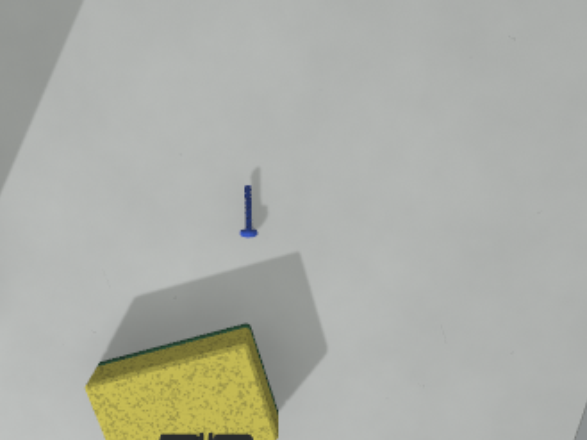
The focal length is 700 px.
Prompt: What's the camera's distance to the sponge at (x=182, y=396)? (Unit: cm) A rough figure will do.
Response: around 39 cm

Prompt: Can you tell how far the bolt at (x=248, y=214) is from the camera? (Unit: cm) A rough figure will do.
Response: around 39 cm

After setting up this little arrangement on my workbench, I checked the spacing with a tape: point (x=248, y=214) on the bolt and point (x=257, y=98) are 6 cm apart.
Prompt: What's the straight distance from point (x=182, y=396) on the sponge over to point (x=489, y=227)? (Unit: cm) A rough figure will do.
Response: around 19 cm

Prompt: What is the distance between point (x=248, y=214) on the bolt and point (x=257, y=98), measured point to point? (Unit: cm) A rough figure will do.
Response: 6 cm

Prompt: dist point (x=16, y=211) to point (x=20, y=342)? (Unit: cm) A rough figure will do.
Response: around 8 cm

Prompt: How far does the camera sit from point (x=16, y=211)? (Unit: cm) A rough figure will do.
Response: around 38 cm

